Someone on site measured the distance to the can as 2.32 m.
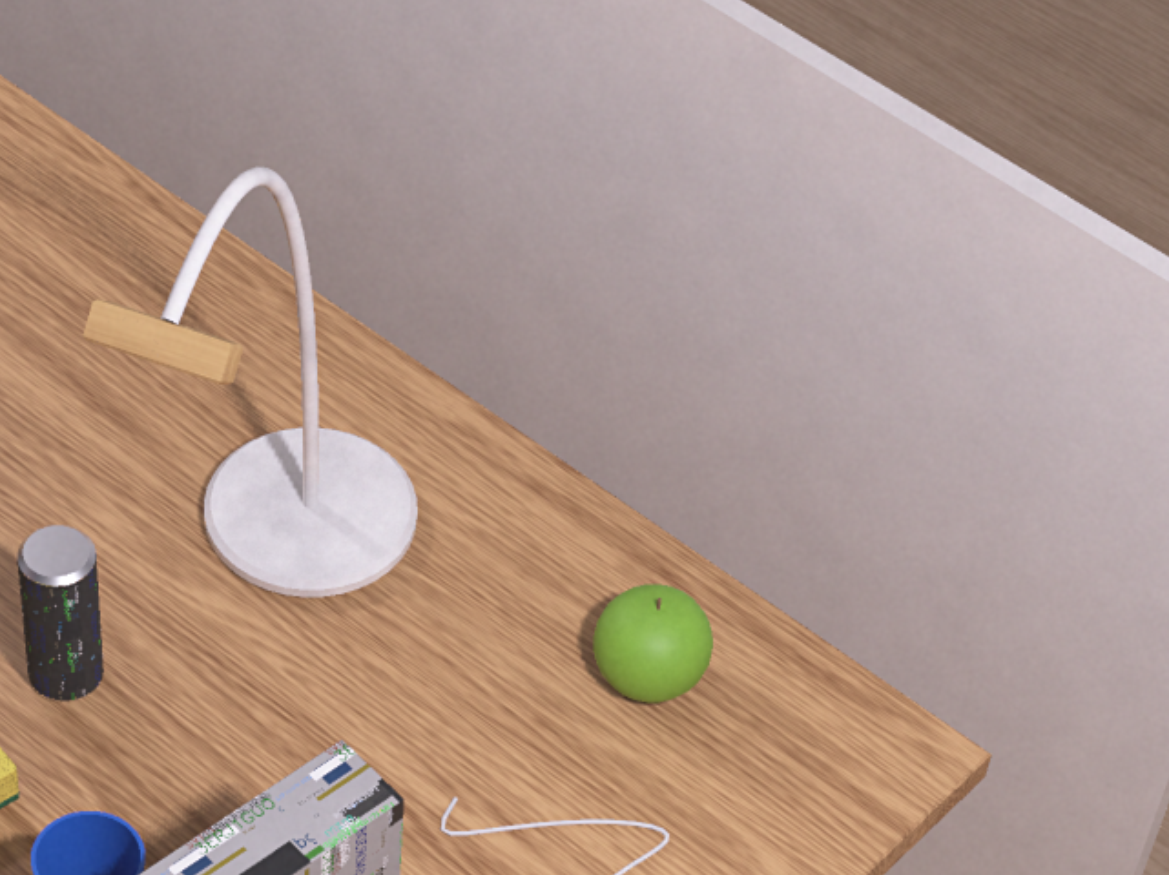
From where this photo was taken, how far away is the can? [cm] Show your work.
Distance ≈ 232.0 cm (as stated)
So the depth is 232.0 cm.
